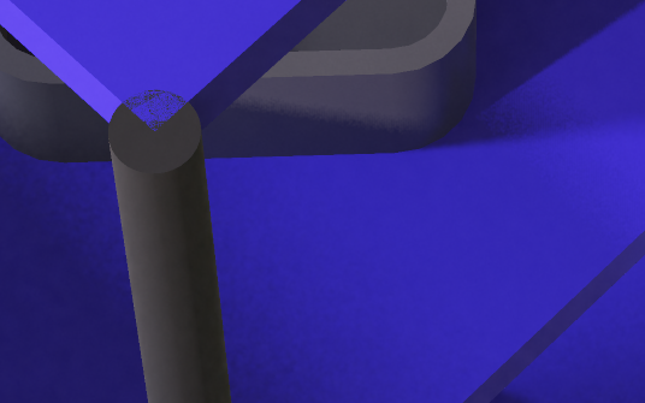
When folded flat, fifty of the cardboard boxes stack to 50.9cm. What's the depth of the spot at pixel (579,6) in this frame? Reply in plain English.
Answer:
133.9cm, roughly.
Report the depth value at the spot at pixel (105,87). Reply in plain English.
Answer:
It's 100.1cm away.
